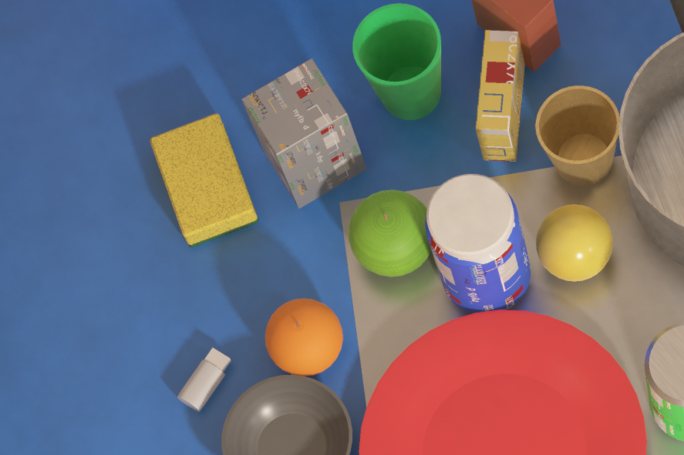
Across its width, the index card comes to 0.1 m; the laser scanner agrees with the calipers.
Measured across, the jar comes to 0.08 m.
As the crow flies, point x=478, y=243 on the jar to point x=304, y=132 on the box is 0.19 m.
